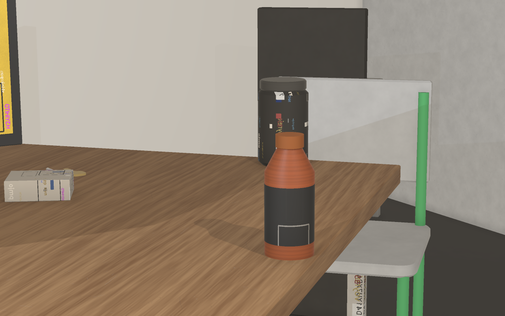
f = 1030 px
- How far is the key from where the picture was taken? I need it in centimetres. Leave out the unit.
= 150.6
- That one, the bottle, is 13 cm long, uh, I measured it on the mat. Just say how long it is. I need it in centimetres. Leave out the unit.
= 13
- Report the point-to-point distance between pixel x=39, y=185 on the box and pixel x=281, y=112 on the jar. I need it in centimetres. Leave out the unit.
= 37.8
